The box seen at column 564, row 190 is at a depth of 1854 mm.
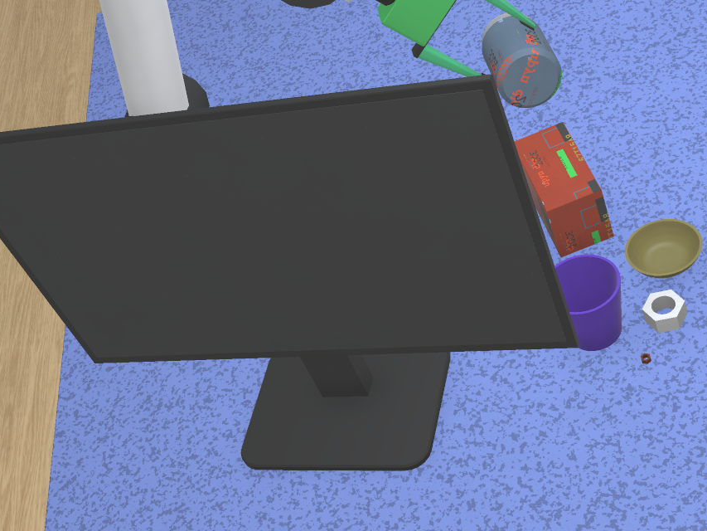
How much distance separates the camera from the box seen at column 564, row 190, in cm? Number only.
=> 185.4
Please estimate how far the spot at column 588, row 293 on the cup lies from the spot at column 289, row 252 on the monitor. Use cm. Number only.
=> 46
